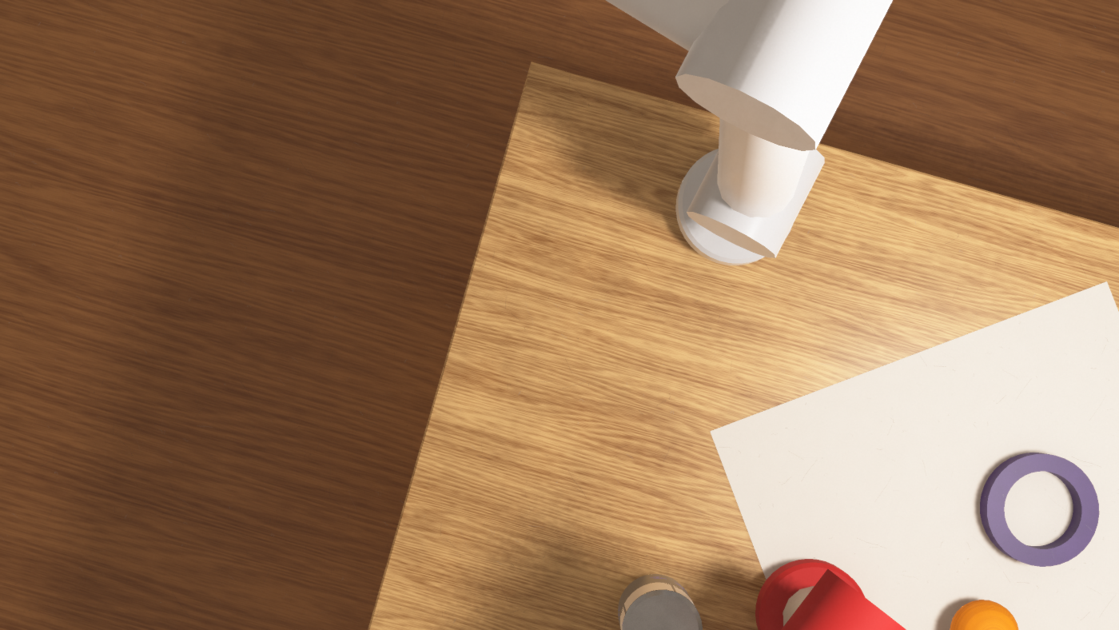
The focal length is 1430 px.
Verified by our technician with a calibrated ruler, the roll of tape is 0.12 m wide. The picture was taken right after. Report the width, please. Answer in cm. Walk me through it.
Actual size = 12.0 cm (as stated)
Answer: 12.0 cm
